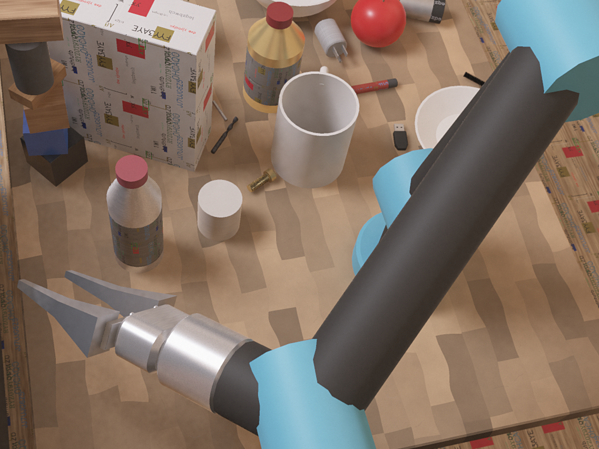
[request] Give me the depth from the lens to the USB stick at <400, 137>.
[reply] 1067 mm
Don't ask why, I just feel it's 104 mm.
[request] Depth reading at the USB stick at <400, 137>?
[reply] 1067 mm
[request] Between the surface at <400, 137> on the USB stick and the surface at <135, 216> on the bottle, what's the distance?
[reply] 376 mm
